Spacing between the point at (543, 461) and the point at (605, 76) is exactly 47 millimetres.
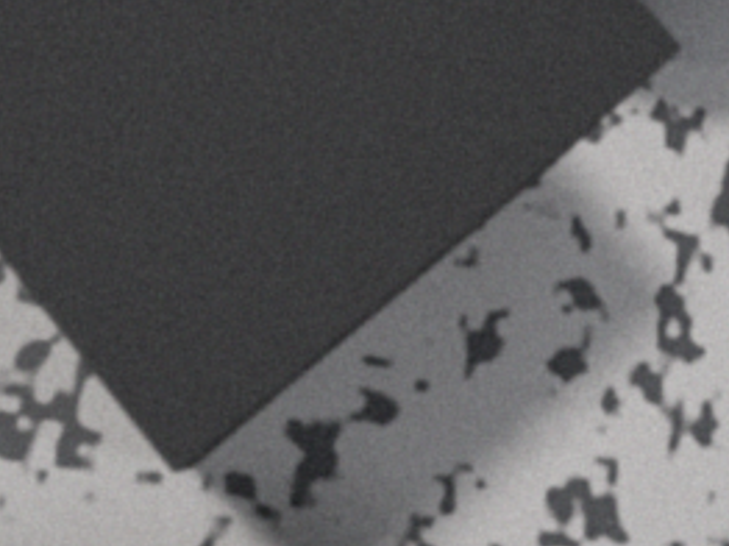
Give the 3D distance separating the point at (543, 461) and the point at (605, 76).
47 millimetres
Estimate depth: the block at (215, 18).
82 millimetres
